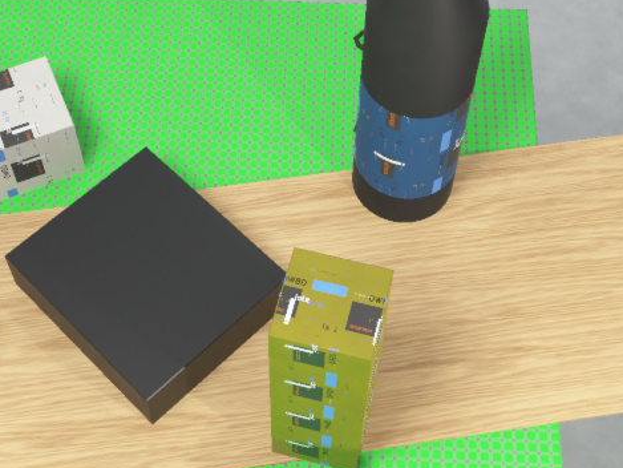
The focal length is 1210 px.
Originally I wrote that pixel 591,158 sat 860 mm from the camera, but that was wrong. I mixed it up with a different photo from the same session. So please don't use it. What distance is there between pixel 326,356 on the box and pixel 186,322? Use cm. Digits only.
20.5
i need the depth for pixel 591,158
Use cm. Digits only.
107.6
